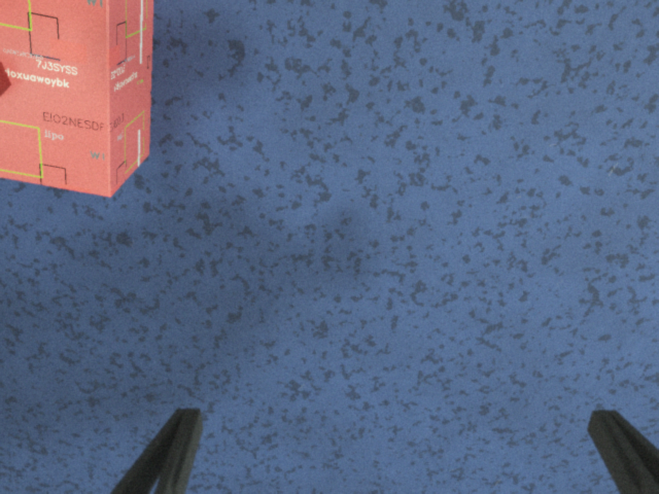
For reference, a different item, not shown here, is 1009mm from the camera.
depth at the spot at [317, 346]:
366mm
